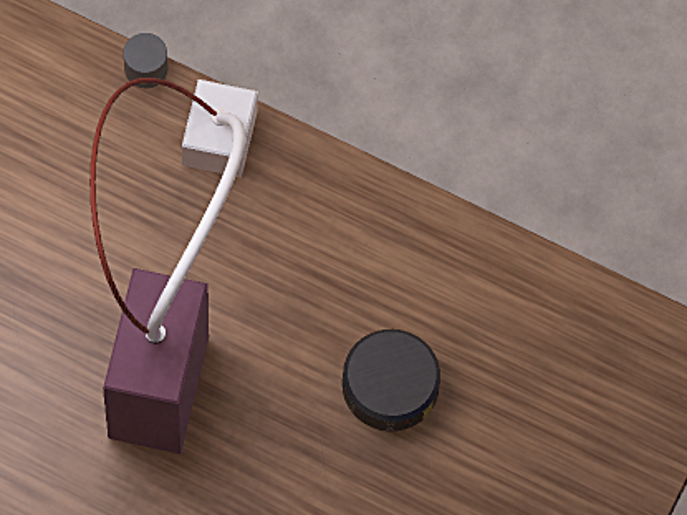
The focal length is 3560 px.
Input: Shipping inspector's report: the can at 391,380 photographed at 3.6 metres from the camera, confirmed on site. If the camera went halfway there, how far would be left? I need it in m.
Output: 1.8 metres.
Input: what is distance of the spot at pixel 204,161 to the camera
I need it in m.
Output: 3.7 metres.
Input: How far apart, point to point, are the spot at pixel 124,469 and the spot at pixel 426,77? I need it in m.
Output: 1.32 metres.
